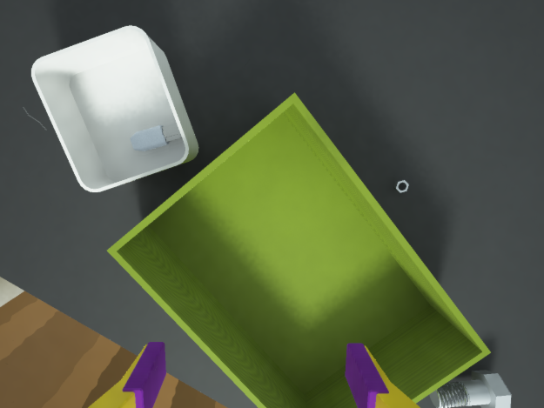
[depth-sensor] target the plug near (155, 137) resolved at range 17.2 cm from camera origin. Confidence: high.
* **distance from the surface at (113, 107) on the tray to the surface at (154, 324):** 13.8 cm
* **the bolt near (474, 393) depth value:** 21.1 cm
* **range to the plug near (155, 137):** 17.2 cm
